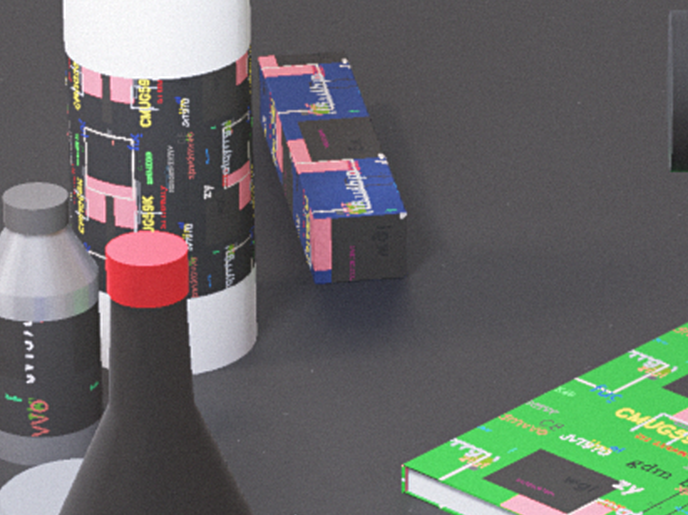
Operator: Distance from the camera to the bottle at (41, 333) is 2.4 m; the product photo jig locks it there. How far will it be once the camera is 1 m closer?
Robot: 1.4 m
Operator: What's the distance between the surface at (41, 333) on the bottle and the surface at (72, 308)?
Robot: roughly 0.02 m
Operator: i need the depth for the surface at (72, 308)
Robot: roughly 2.4 m
